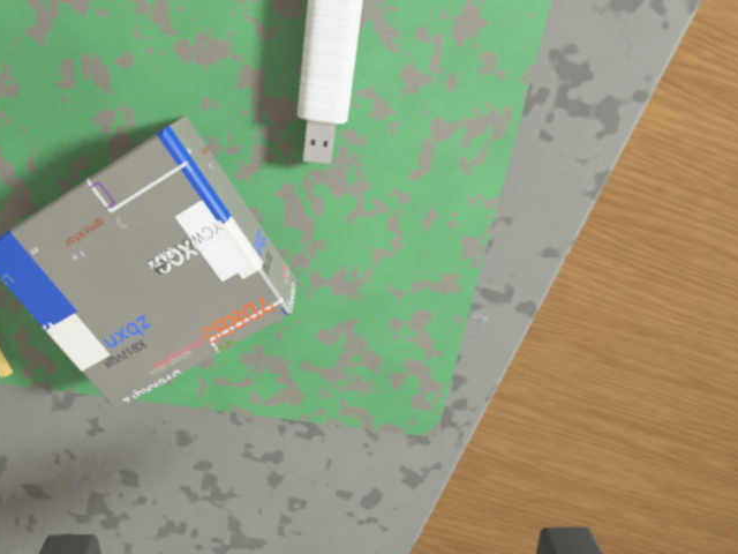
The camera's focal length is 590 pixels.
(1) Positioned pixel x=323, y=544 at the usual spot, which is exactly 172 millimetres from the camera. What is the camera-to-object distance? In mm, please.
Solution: 172 millimetres.
